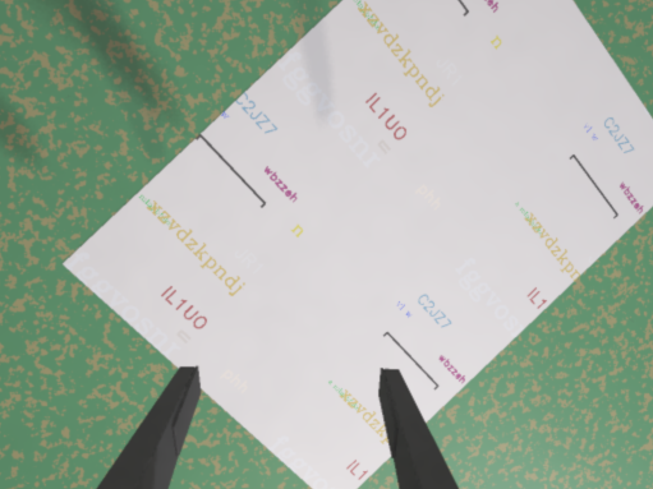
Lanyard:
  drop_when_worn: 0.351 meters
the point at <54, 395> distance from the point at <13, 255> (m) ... 0.076
